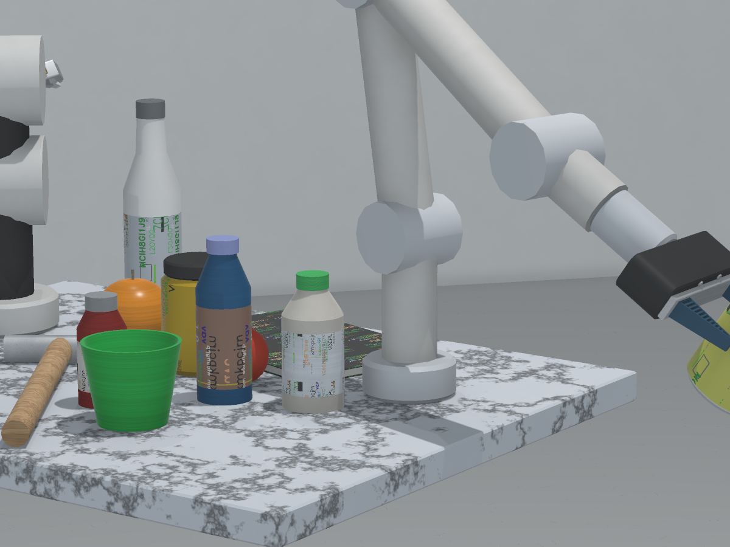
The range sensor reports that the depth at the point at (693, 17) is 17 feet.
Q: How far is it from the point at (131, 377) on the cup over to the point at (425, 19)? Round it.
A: 1 foot.
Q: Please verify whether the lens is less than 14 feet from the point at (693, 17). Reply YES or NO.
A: NO.
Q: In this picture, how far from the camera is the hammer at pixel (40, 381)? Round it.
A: 7 feet.
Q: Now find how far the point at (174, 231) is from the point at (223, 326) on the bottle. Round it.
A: 1 foot.
